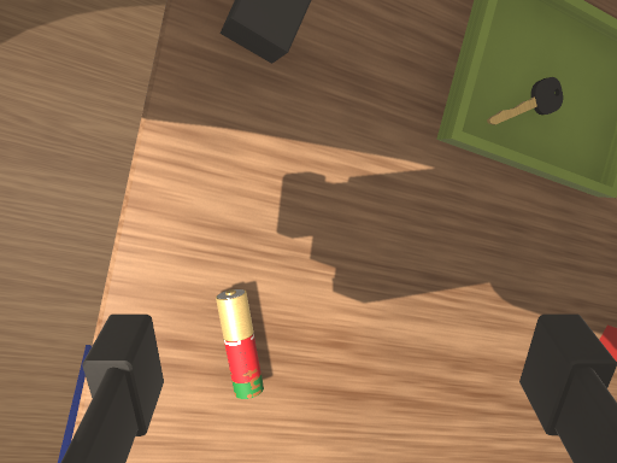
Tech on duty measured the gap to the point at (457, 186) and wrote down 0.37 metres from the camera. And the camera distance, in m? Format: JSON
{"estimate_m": 0.37}
